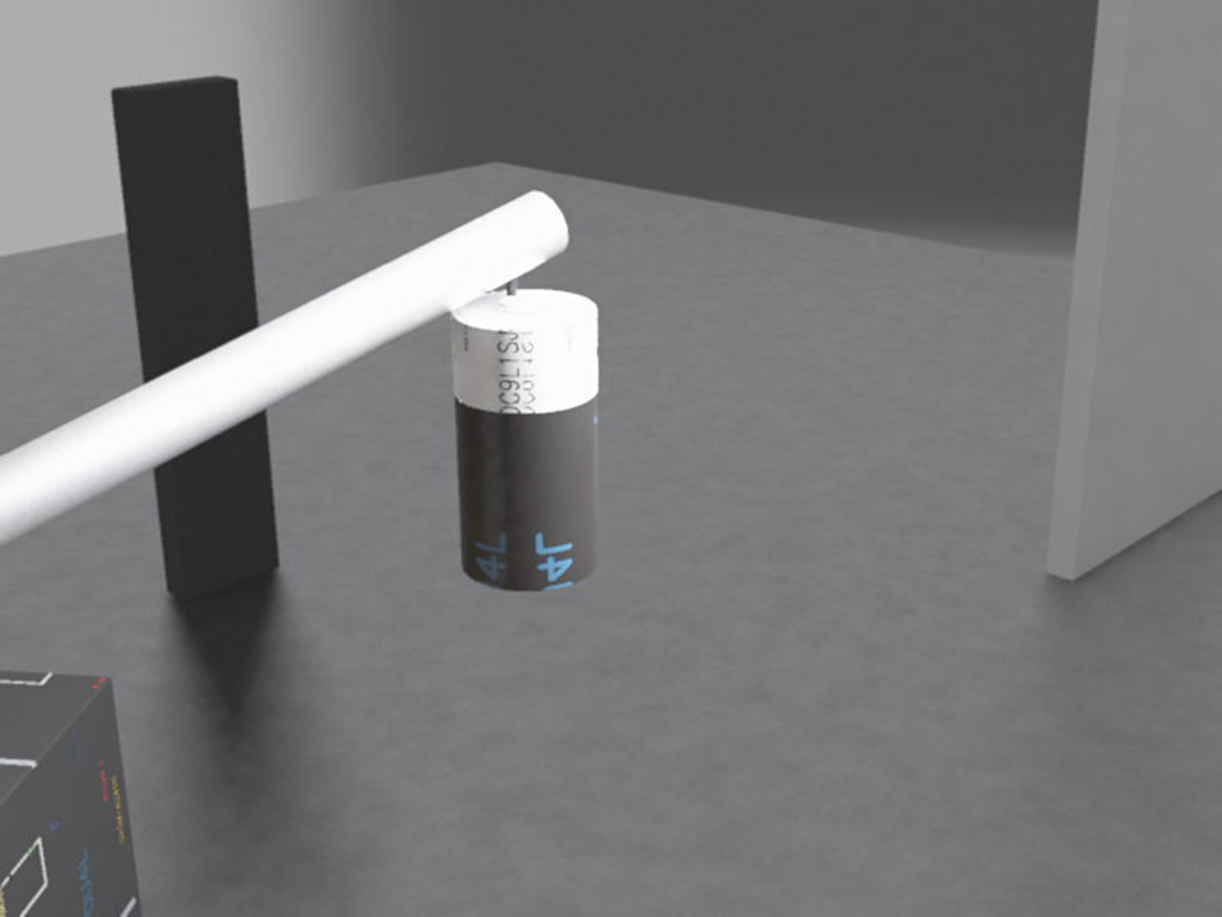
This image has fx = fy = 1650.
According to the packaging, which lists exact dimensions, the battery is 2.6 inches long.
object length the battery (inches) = 2.6
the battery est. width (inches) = 1.2
